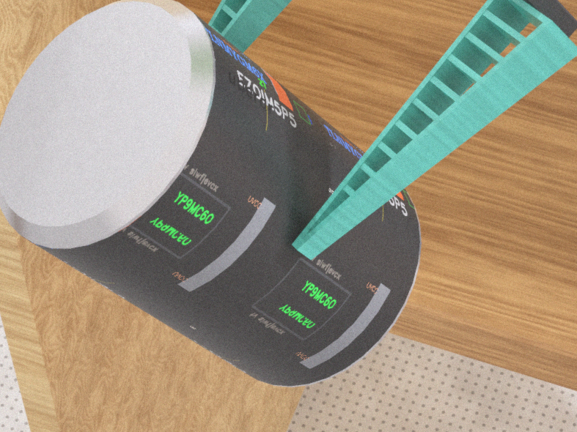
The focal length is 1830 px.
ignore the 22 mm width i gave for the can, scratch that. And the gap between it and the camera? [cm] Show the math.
Physical size ≈ 7.2 cm
Edges: (141, 309), (280, 83)
Apparent size = sqrt((280 - 141)^2 + (309 - 83)^2) = 265 px
Depth = focal length * physical size / apparent size = 1830 * 7.2 / 265 = 49.7 cm
